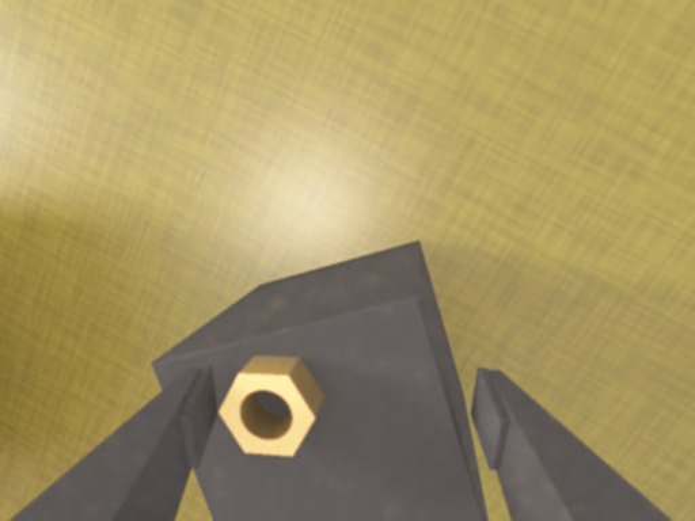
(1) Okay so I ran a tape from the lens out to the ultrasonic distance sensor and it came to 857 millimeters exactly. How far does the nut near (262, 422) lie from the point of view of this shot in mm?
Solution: 107
